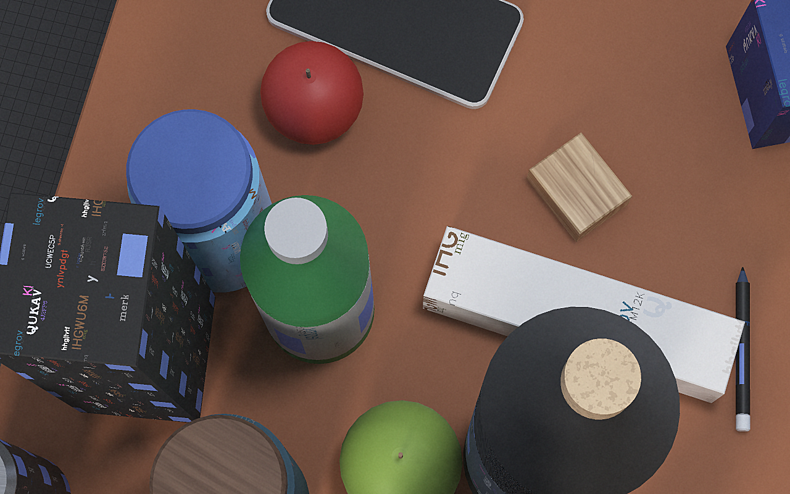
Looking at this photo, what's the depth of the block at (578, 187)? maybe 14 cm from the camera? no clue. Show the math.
Actual span: about 4.4 cm
Endpoints: (550, 209), (607, 164)
Span in pixels = sqrt((607 - 550)^2 + (209 - 164)^2) = 73 px
Focal length: about 1490 px
Depth = focal length * actual span / span in pixels = 1490 * 4.4 / 73 = 89.8 cm
